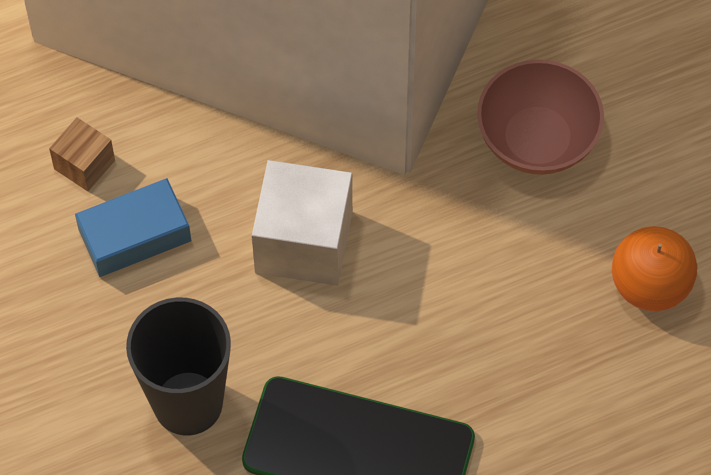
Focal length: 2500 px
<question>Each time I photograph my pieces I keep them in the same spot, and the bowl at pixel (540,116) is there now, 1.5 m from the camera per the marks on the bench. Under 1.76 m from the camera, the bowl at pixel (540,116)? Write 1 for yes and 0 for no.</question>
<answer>1</answer>
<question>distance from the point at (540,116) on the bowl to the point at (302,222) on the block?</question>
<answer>0.18 m.</answer>
